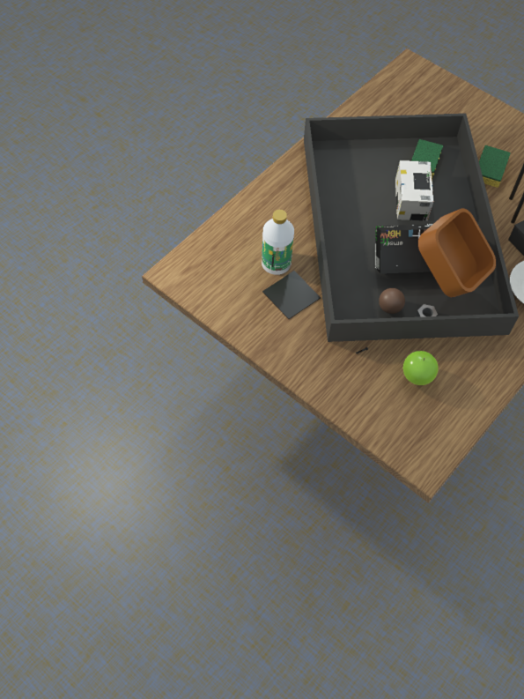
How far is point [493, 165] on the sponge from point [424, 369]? A straight line from point [493, 165] on the sponge to point [424, 369] would be 0.64m long.
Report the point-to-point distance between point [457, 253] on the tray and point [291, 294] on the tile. Between point [457, 253] on the tray and point [291, 294] on the tile, the distance is 0.37m.
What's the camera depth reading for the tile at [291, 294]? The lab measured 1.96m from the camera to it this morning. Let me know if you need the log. The camera sees the tile at [291, 294] at a depth of 1.96m.
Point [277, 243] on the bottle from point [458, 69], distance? The segment joining point [277, 243] on the bottle and point [458, 69] has a length of 1.82m.
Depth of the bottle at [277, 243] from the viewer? The bottle at [277, 243] is at a depth of 1.89m.
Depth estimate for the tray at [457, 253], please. The range from the camera to the tray at [457, 253] is 1.91m.
